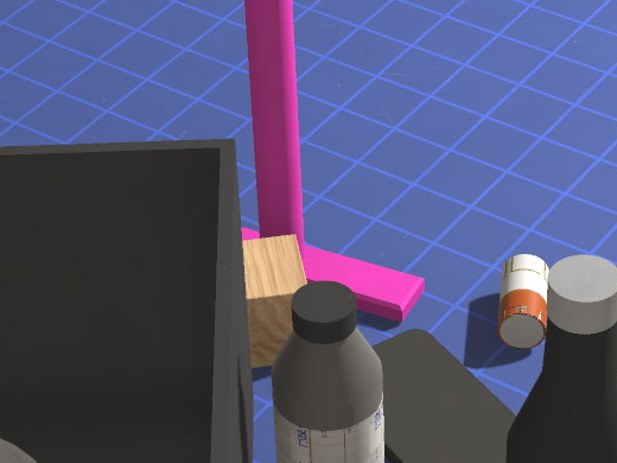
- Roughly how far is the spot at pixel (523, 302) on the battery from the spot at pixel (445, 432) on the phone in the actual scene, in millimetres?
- 94 mm
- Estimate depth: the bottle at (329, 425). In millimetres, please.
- 1094 mm
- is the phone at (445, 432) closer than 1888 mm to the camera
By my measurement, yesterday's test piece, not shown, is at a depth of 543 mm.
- Yes
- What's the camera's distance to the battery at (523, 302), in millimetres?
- 1253 mm
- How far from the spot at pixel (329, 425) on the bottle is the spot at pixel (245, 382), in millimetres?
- 68 mm
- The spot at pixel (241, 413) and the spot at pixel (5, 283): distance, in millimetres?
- 158 mm
